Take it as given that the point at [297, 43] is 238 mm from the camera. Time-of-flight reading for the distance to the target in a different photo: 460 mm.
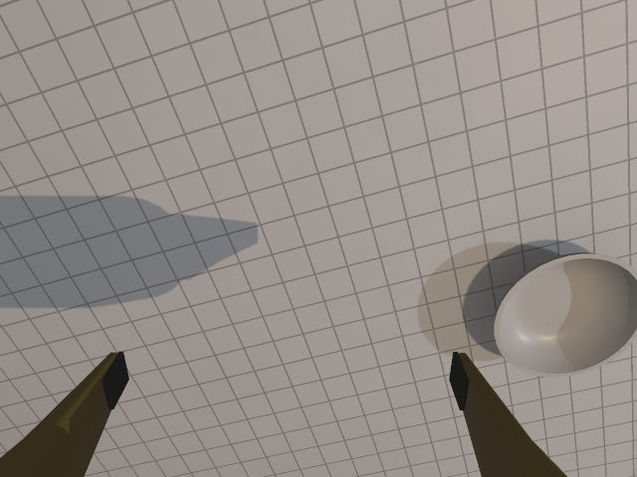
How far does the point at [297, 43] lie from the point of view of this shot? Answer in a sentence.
The distance between the lens and the point at [297, 43] is 238 mm.
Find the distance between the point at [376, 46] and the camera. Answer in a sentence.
The range from the camera to the point at [376, 46] is 239 mm.
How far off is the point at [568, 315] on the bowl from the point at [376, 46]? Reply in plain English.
Straight-line distance, the point at [568, 315] on the bowl to the point at [376, 46]: 202 mm.
